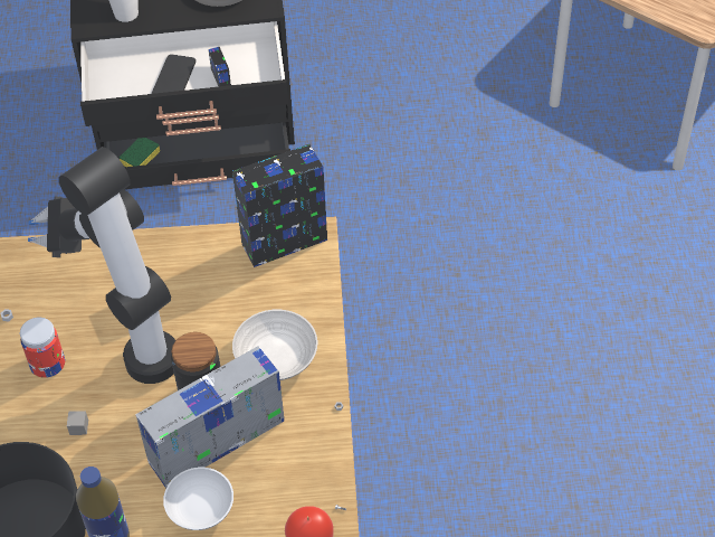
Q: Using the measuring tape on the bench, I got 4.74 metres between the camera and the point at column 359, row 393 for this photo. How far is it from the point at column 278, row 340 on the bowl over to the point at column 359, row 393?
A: around 1.16 metres
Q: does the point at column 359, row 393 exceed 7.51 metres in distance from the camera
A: nope
